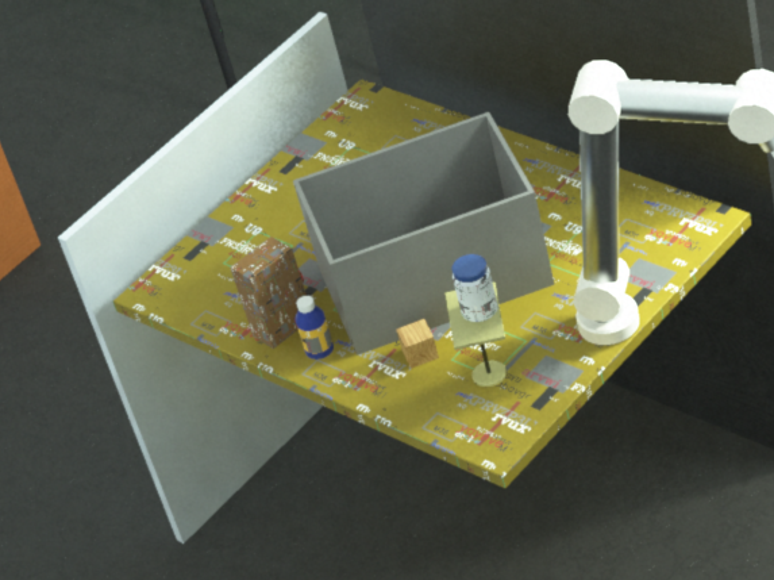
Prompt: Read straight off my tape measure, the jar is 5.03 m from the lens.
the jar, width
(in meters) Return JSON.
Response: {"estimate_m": 0.08}

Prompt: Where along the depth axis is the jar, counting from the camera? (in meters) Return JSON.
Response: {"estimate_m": 5.03}

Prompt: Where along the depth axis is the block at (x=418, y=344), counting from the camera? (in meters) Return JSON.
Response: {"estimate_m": 5.27}

